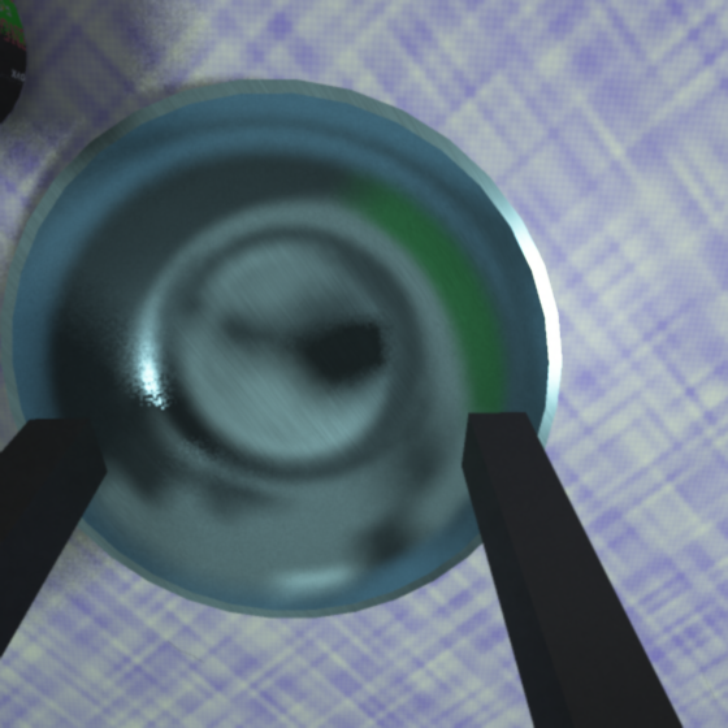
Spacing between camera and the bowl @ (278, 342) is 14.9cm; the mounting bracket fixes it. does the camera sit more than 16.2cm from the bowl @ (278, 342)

No.

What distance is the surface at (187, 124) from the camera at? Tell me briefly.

11.4cm.

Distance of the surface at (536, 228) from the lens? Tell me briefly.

14.4cm from the camera.

